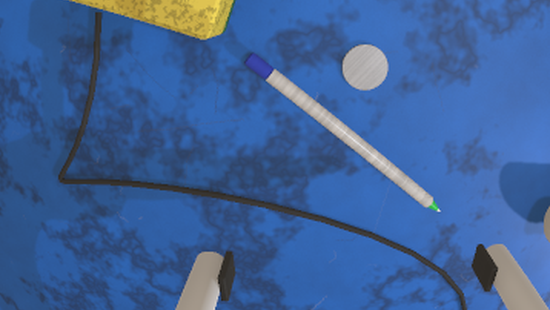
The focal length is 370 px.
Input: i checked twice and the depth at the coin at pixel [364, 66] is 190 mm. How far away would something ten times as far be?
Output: 1900 mm.
